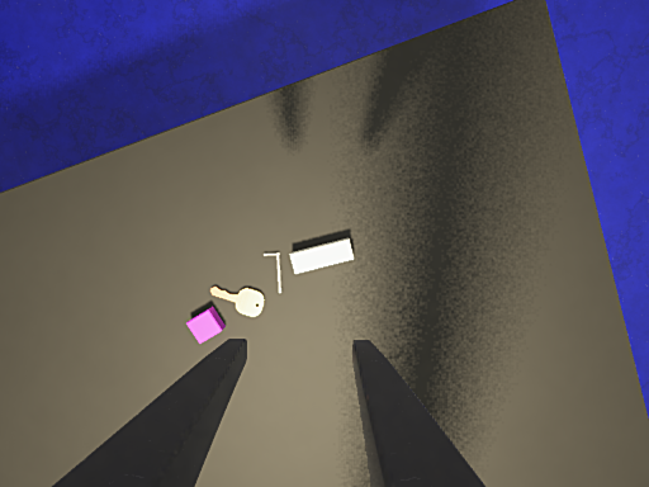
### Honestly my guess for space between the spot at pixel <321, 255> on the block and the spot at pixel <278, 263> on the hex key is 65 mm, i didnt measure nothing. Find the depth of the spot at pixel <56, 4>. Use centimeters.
111.4 cm

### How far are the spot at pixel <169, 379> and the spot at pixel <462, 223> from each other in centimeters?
34.1 cm

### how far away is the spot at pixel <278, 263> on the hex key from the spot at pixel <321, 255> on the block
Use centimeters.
4.6 cm

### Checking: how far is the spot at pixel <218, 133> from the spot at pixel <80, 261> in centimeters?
19.3 cm

